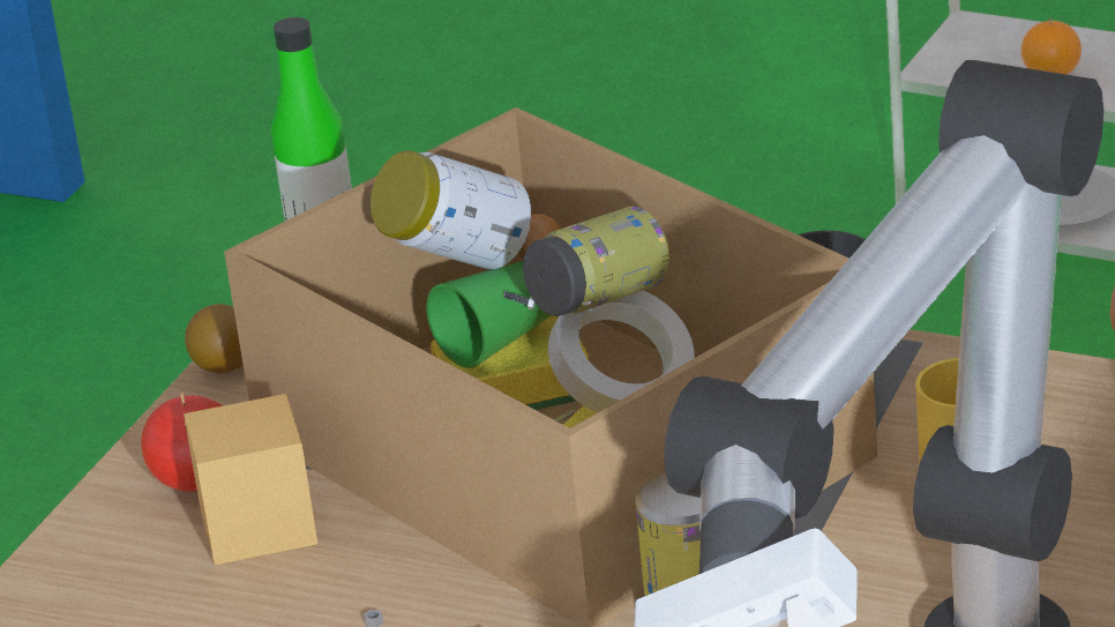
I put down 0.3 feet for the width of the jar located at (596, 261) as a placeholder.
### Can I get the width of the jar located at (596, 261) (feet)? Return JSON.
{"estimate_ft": 0.2}

